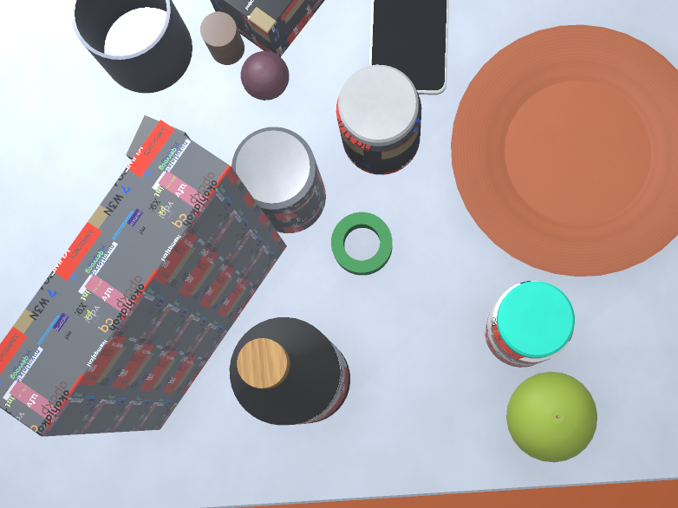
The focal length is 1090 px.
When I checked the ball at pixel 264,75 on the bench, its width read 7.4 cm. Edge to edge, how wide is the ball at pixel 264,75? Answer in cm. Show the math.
Real span = 7.4 cm, as given
There's nothing to calculate: the width is 7.4 cm.
